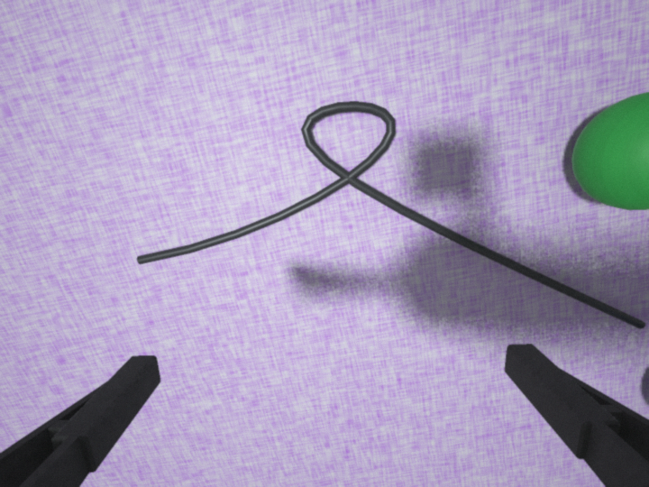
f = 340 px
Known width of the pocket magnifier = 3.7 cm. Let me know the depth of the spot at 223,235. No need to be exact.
Measured from the camera, the spot at 223,235 is 20 cm away.

